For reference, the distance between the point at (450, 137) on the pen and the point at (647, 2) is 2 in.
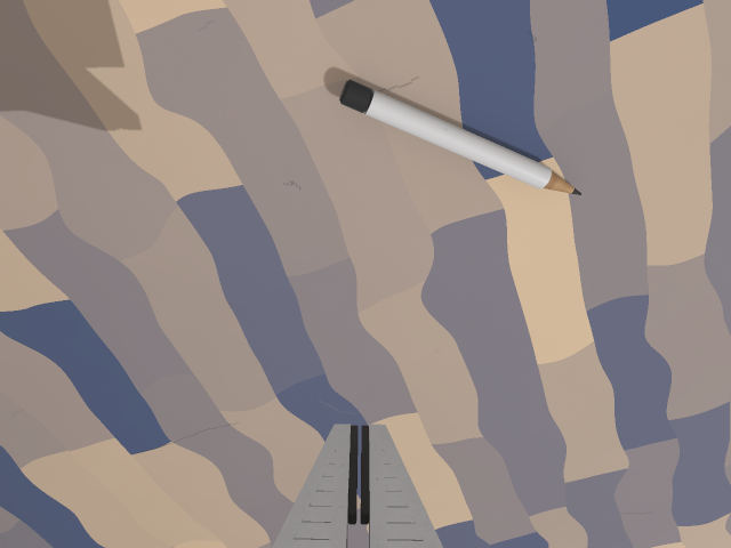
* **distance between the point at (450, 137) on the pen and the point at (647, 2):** 2 in
